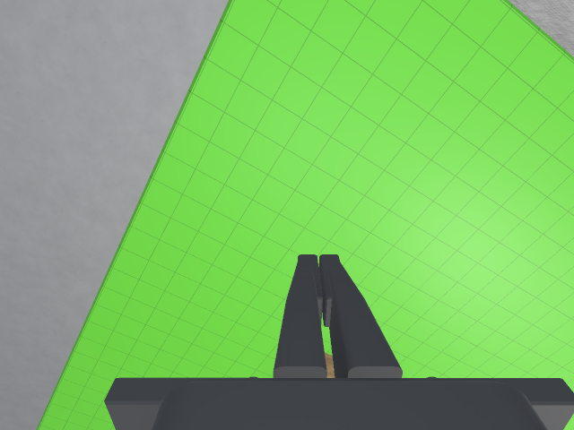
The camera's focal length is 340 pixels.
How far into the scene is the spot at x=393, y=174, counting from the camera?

About 21.1 cm.

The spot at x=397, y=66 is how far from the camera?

About 18.3 cm.

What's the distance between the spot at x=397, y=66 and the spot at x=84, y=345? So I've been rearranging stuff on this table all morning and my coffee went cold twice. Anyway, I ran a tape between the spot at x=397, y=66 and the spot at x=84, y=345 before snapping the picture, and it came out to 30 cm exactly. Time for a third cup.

30 cm.

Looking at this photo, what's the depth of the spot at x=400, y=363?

About 27.8 cm.

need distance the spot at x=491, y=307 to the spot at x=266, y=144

About 20.3 cm.

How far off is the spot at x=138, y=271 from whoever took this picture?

About 23.8 cm.

